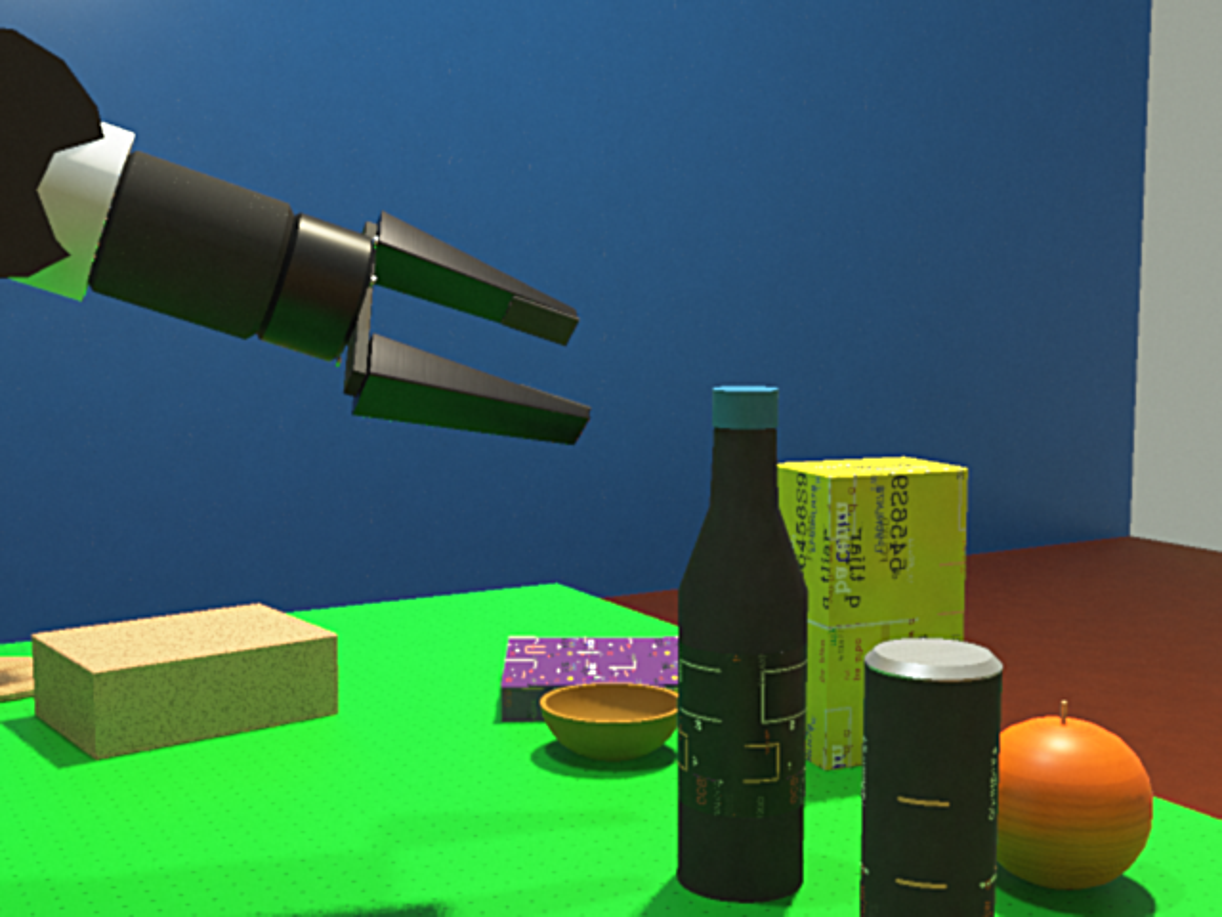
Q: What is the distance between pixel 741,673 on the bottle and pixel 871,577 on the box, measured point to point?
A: 0.218 metres
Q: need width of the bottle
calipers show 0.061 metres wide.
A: 0.061 metres wide.
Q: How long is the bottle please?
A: It's 0.245 metres long.
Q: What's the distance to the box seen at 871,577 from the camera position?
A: Depth: 0.89 metres.
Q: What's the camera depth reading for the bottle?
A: It's 0.684 metres away.
